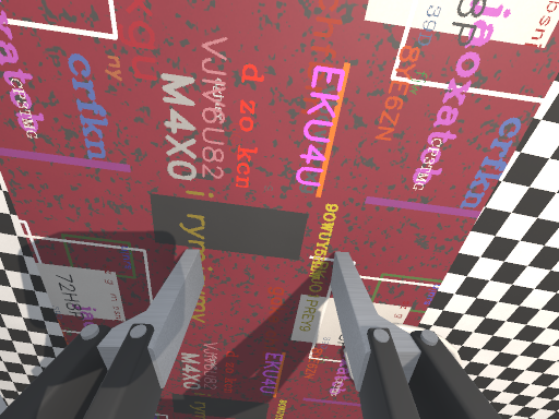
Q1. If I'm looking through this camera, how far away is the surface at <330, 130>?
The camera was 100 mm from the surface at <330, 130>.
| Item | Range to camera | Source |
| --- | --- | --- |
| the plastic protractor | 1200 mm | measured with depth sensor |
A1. 100 mm, going by the figure you gave.

